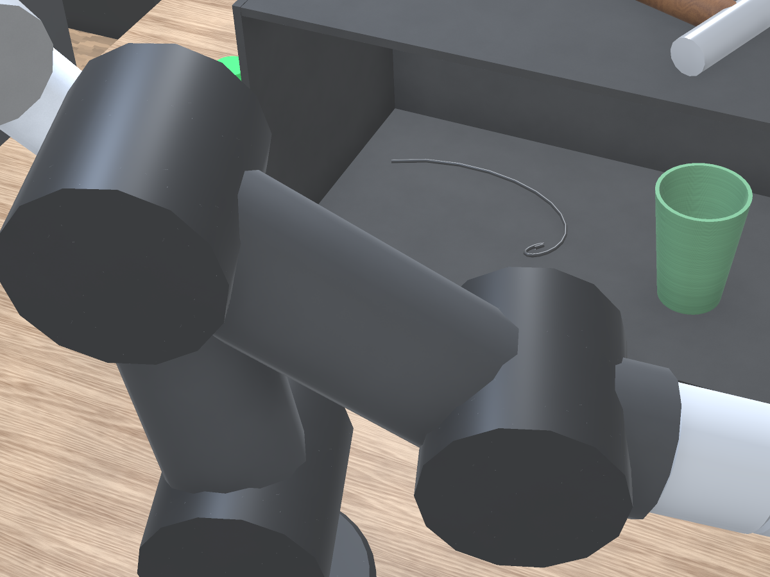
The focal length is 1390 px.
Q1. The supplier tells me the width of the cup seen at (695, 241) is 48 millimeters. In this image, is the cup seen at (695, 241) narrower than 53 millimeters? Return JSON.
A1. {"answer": true}

